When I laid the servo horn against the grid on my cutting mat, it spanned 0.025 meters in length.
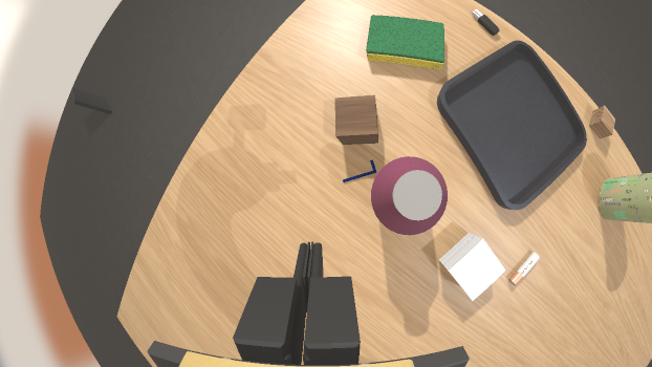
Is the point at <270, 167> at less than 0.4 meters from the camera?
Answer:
Yes.
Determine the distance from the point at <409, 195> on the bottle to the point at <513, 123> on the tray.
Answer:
0.247 meters
